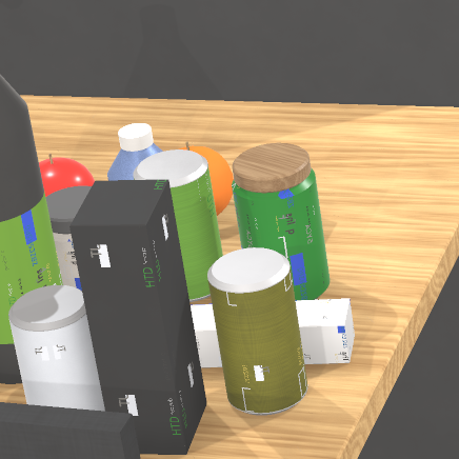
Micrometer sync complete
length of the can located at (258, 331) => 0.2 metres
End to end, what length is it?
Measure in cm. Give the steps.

Real size ≈ 20.0 cm (as stated)
There's nothing to calculate: the length is 20.0 cm.
